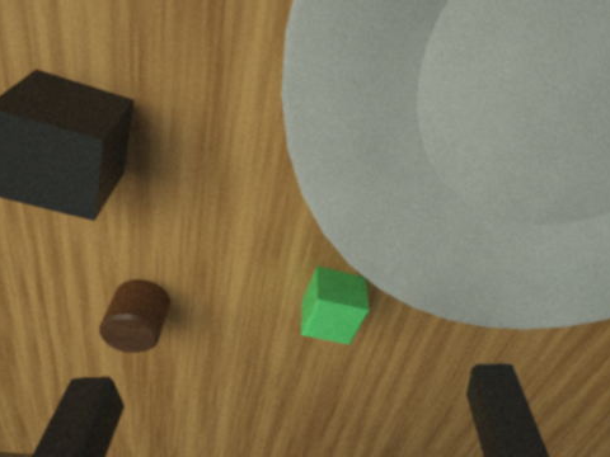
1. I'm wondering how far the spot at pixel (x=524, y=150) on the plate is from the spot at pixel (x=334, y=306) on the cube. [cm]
That's roughly 9.8cm.
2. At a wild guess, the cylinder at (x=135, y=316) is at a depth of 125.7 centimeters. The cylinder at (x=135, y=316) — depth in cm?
Looks like 21.1cm.
